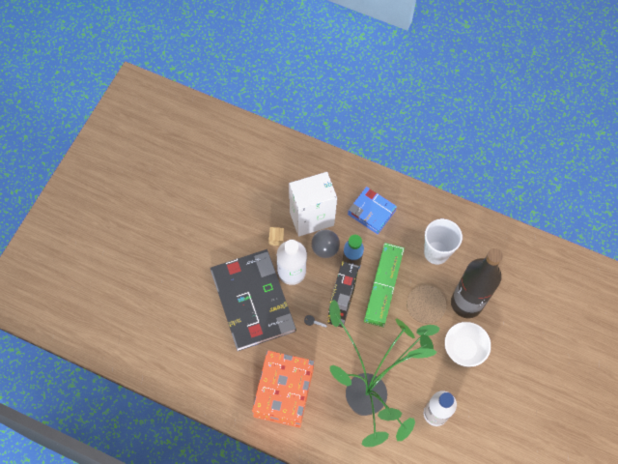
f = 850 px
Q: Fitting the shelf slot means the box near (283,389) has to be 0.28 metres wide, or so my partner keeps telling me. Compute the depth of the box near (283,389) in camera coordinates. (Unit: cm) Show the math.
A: Real size ~ 10.4 cm
Opposite edges: (259, 383), (307, 394)
Apparent size = sqrt((307 - 259)**2 + (394 - 383)**2) = 49 px
Distance from the camera = focal length * real size / apparent size = 850 * 10.4 / 49 = 180.4 cm
